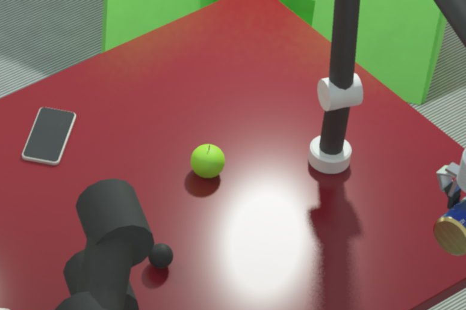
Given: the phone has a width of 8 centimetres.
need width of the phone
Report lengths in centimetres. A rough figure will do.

I'll go with the given 8 centimetres.

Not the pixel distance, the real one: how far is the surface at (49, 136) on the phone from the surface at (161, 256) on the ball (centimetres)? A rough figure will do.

I get 43 centimetres.

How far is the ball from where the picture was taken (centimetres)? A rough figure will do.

It's 364 centimetres away.

